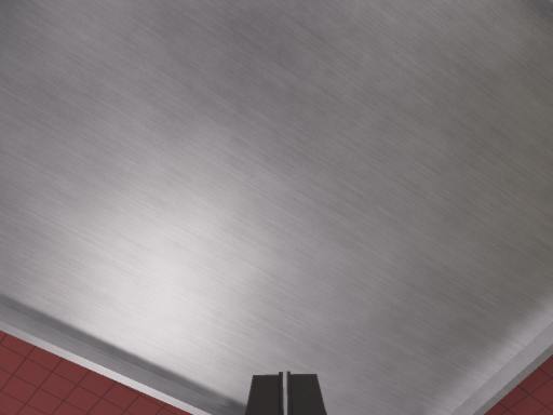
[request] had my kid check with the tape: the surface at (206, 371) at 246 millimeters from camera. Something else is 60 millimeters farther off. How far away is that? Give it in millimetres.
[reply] That comes to 306 millimeters.
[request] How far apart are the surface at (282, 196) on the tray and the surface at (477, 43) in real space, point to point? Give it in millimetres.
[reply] It comes to 93 millimeters.
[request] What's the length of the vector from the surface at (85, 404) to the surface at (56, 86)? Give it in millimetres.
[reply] 169 millimeters
